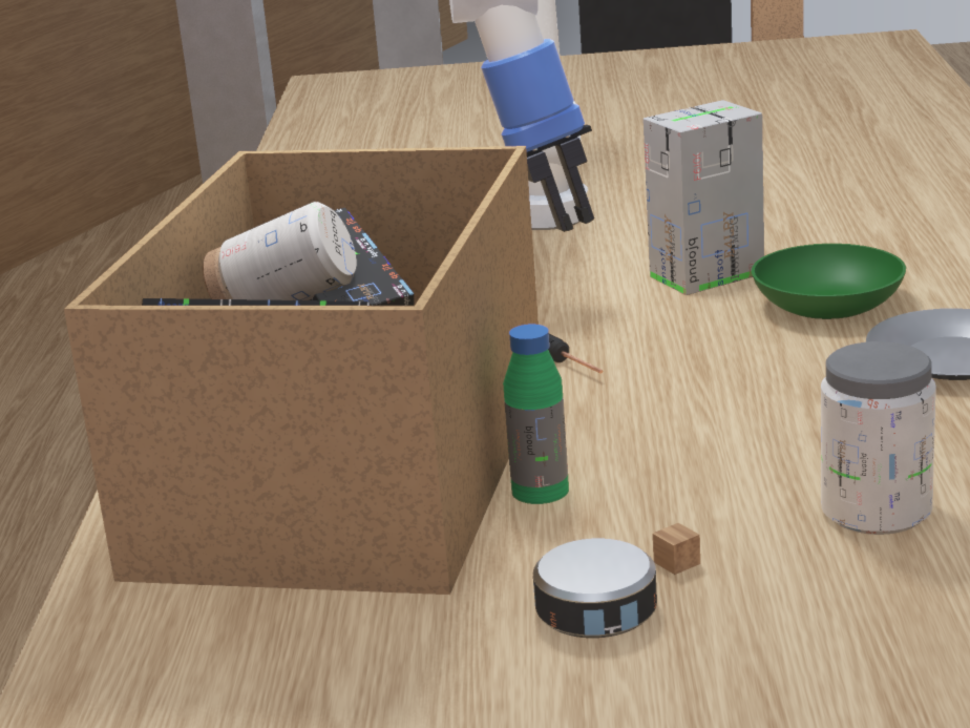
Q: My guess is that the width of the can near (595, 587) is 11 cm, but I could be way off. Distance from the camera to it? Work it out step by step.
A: Physical span ≈ 8.4 cm
Edge pixels: (533, 588), (656, 588)
Span in pixels = 656 - 533 = 123 px
Focal length ≈ 1800 px
Depth = focal length · physical span / span in pixels = 1800 · 8.4 / 123 = 122.9 cm
